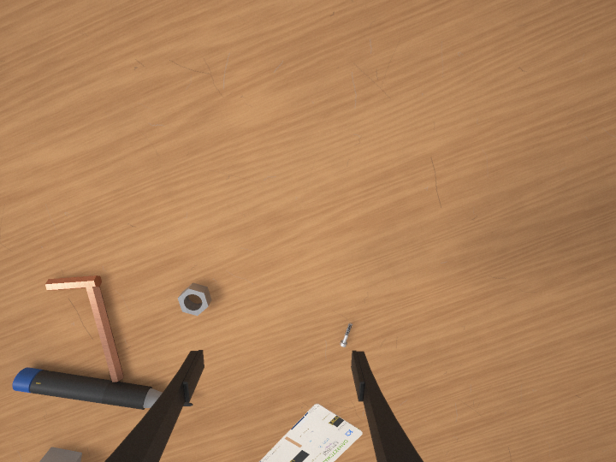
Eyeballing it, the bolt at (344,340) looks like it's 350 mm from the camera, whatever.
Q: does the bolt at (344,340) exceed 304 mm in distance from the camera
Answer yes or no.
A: no
